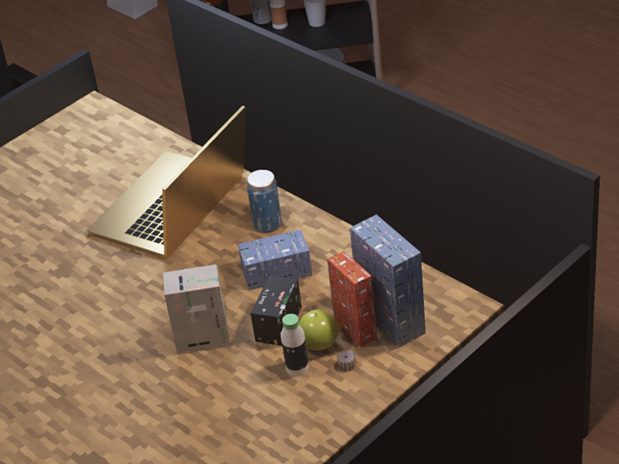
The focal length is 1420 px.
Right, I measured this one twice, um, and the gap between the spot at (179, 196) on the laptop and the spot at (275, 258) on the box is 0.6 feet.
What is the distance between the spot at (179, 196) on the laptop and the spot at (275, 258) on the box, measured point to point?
0.6 feet
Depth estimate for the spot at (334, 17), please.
Approx. 10.9 feet
